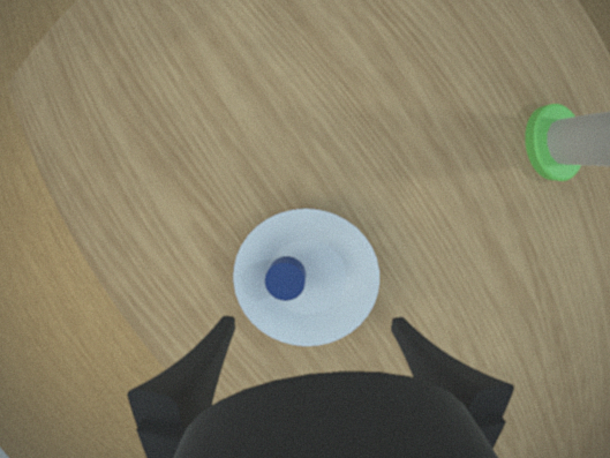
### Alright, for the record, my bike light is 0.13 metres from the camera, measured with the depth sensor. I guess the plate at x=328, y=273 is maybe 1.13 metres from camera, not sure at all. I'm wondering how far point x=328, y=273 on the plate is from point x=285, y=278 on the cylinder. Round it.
Roughly 0.05 metres.

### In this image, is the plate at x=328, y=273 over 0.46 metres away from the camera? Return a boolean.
False

